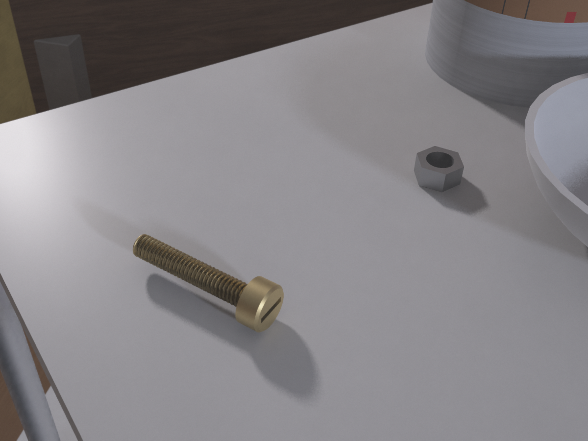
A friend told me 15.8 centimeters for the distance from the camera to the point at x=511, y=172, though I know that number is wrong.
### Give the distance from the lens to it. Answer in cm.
27.4 centimeters

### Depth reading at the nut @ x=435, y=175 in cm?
26 centimeters

